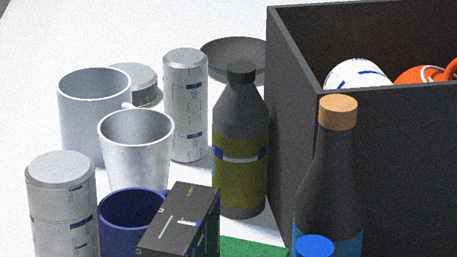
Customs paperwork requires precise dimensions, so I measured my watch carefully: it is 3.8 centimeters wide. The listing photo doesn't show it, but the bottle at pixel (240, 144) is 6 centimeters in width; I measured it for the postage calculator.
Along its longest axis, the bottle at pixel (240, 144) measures 18.1 centimeters.
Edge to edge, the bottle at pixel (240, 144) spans 6 centimeters.
